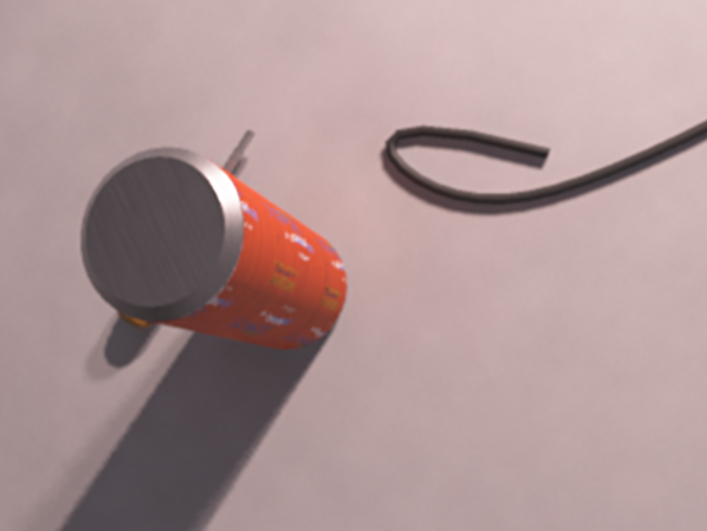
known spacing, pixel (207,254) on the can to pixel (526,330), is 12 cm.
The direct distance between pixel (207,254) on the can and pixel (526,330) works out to 12 cm.
